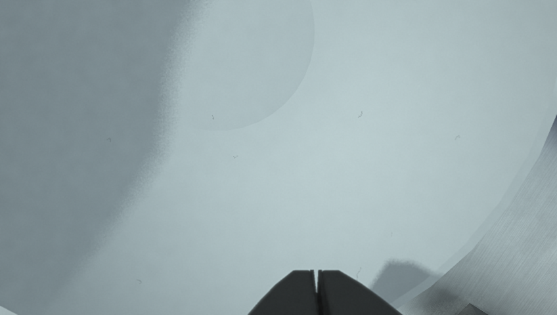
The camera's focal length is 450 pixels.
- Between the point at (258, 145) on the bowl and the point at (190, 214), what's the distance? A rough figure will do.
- The distance is about 4 centimeters.
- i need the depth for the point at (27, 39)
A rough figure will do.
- 14 centimeters from the camera.
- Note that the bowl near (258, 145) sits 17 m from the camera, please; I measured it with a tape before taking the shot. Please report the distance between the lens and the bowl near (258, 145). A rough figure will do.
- About 17 centimeters, going by the photo. Is 17 m a typo?
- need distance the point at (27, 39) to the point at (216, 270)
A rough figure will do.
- Approximately 10 centimeters.
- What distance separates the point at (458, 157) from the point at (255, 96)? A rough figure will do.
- Close to 7 centimeters.
